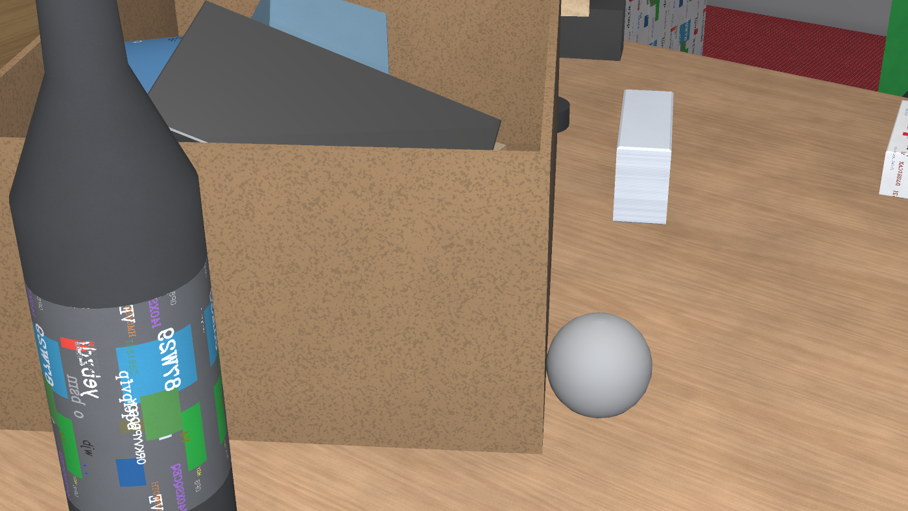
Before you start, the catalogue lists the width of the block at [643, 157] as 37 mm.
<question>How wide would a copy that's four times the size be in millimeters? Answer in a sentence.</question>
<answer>It works out to 148 mm.</answer>
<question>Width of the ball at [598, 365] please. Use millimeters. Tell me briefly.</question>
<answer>56 mm</answer>
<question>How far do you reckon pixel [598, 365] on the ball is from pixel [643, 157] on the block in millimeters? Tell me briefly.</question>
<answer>252 mm</answer>
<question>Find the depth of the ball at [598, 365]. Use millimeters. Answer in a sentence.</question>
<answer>That's 673 mm.</answer>
